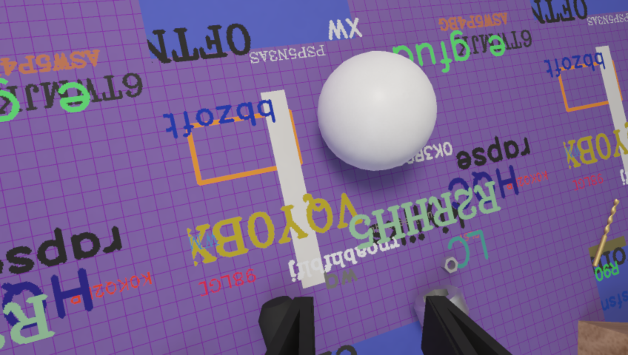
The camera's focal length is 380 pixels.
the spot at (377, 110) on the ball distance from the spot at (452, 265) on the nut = 13.5 centimeters
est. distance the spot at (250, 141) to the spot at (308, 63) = 6.4 centimeters
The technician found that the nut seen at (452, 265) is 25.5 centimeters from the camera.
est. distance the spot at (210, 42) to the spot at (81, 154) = 9.4 centimeters
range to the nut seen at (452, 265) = 25.5 centimeters
